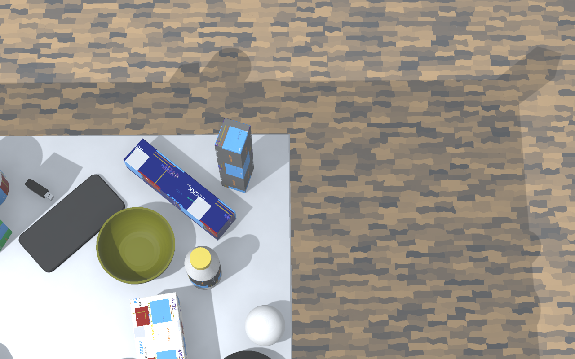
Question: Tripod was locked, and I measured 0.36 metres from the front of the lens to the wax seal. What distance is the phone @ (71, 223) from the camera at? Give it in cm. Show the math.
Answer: Real span ≈ 15.5 cm
Edges: (32, 257), (111, 189)
Span in pixels = √((111 − 32)² + (257 − 189)²) = 104 px
Focal length ≈ 1040 px
Depth = focal length × real span ÷ span in pixels = 1040 × 15.5 ÷ 104 = 155.0 cm
